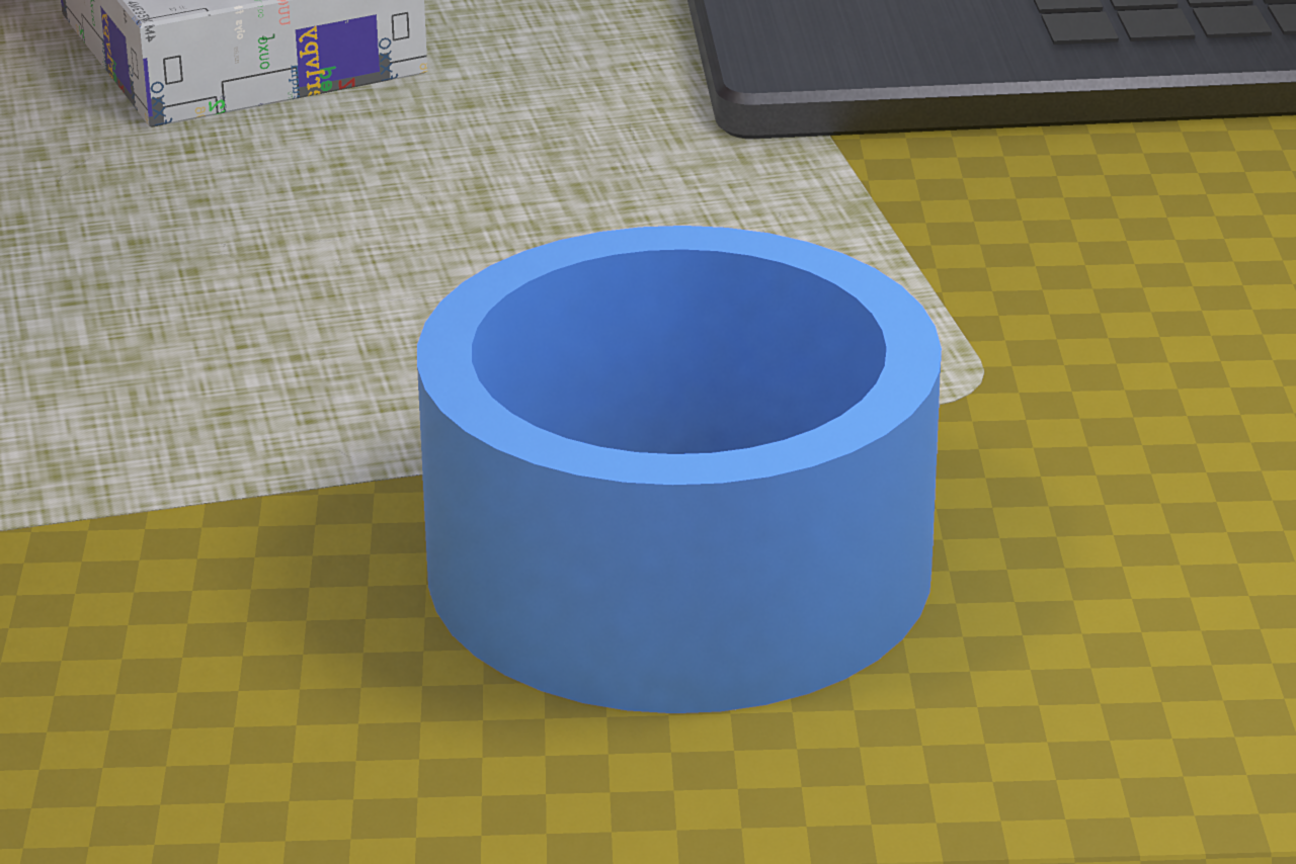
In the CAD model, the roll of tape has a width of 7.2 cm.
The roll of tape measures 7.2 cm across.
